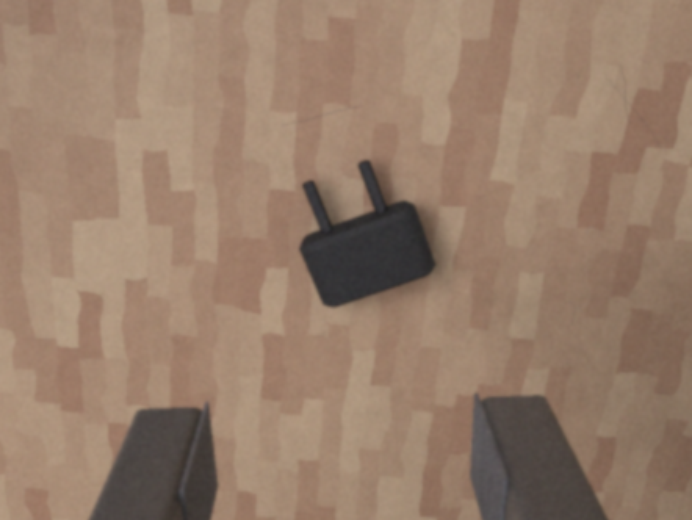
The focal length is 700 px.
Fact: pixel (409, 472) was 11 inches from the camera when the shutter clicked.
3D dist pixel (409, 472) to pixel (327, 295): 4 inches.
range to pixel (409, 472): 11 inches.
